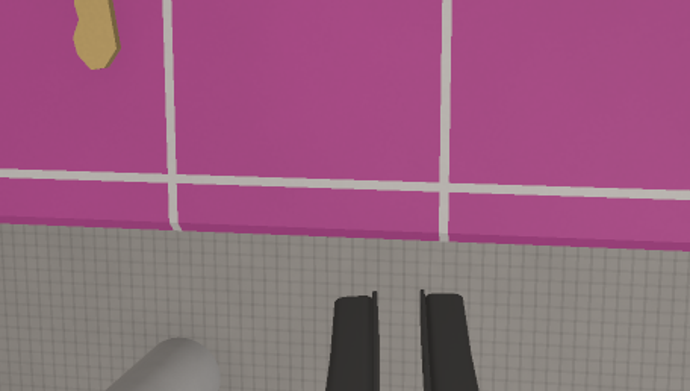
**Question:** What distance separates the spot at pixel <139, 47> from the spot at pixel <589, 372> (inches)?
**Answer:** 33.7 in

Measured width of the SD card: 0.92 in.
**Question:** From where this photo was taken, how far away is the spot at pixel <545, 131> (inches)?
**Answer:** 5.8 in

